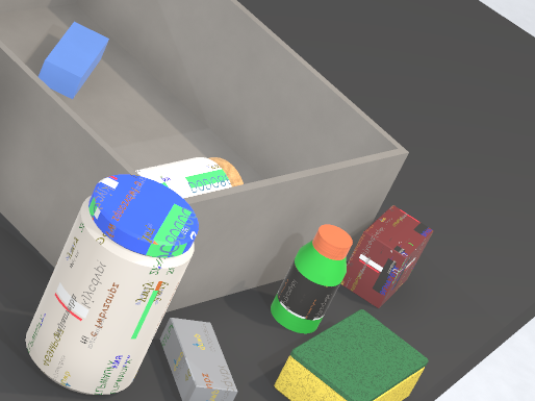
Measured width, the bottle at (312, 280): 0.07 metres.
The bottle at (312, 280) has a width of 0.07 metres.
